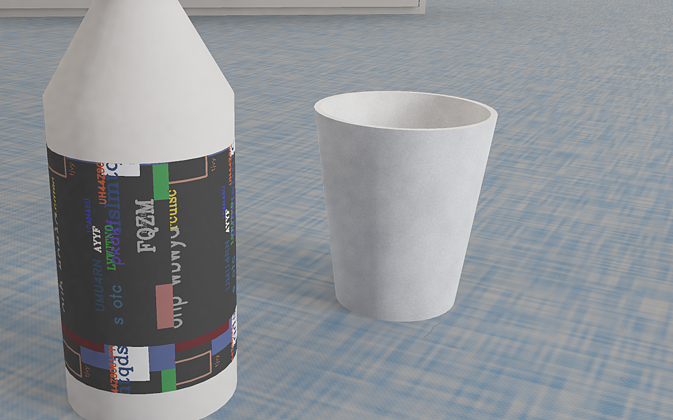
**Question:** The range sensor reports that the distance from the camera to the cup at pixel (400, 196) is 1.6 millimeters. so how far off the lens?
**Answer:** Roughly 365 millimeters. The 1.6 millimeters figure must have the wrong number or unit.

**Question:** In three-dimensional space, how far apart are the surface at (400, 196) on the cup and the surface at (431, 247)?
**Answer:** 30 millimeters

